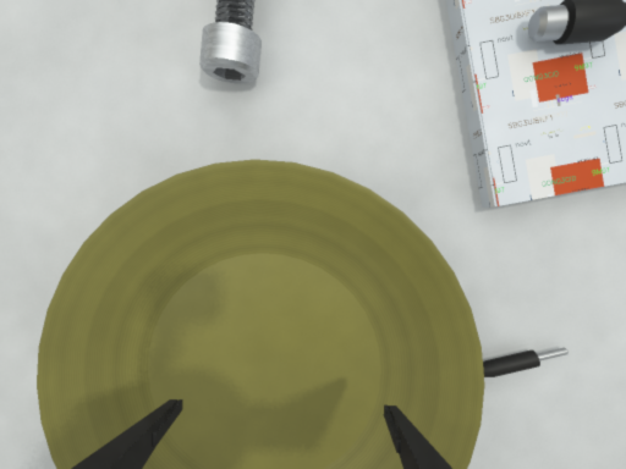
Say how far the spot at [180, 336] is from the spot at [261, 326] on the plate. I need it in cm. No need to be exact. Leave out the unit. 5
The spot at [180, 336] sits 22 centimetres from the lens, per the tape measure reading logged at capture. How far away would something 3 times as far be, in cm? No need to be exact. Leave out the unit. 66
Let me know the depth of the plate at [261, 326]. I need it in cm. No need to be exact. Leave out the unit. 22
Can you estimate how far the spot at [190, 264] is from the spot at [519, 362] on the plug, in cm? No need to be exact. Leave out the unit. 19
